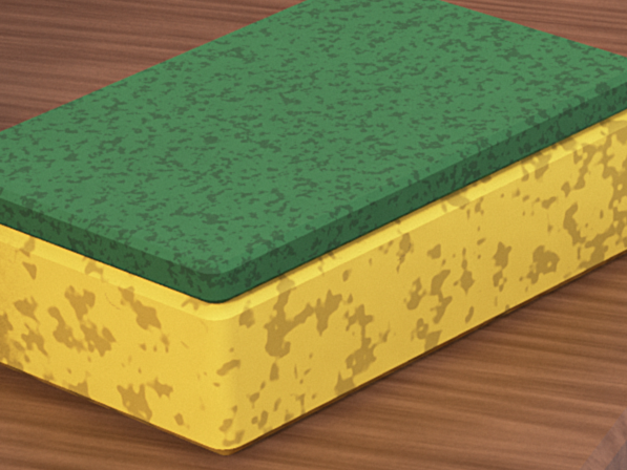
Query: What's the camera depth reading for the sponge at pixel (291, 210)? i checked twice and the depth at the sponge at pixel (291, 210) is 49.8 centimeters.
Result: 49.8 centimeters.
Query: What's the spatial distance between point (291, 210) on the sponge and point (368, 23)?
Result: Approx. 5.2 centimeters.
